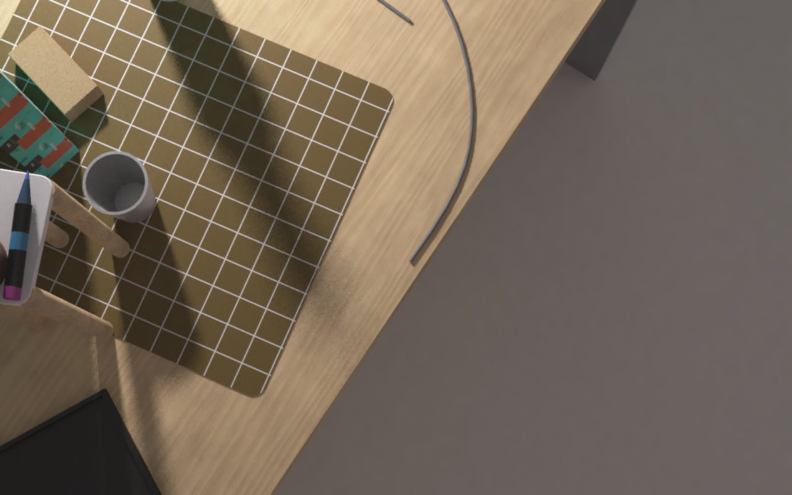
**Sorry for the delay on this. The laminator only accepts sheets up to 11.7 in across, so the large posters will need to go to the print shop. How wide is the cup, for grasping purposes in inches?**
Just about 3 in.

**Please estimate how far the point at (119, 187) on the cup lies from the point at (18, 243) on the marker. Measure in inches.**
That's roughly 12.9 in.

